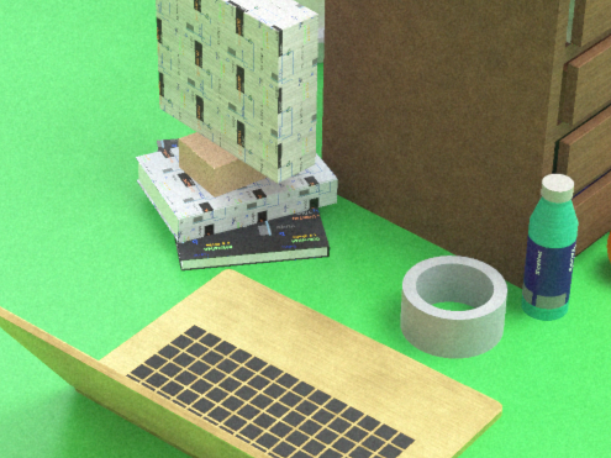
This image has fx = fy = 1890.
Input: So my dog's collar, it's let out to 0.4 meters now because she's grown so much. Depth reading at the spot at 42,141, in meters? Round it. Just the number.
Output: 2.1
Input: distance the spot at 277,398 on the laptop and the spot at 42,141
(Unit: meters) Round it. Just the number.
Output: 0.5
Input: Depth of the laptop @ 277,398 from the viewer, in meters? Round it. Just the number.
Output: 1.7
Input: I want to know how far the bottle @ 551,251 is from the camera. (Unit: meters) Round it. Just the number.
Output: 1.8
